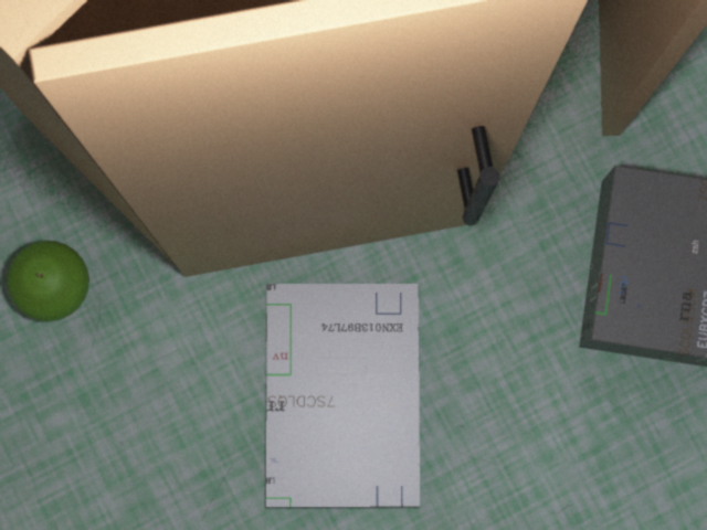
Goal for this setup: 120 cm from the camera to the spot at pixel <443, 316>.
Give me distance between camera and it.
132.5 cm
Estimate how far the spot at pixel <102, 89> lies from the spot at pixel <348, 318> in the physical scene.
61.3 cm
